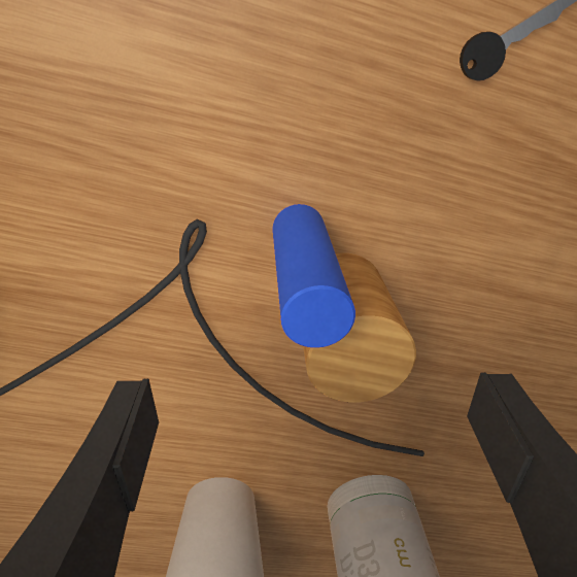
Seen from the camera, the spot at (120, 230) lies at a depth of 8.7 in.
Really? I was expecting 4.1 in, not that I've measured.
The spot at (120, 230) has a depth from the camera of 8.7 in.
